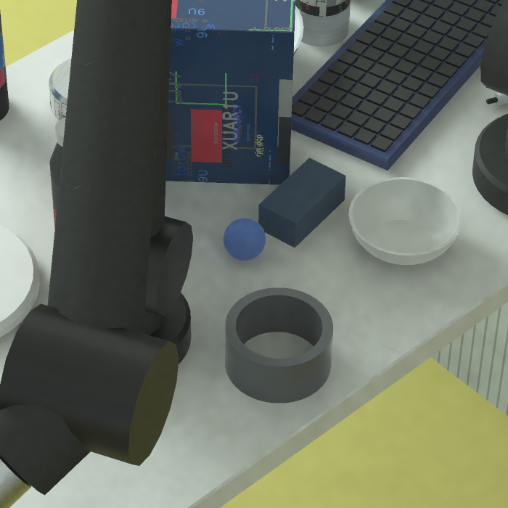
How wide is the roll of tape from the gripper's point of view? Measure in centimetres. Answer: 9 centimeters wide.
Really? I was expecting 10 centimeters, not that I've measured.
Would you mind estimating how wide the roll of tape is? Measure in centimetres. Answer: 9 centimeters, roughly.
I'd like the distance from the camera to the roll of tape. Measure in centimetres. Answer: Maybe 184 centimeters.
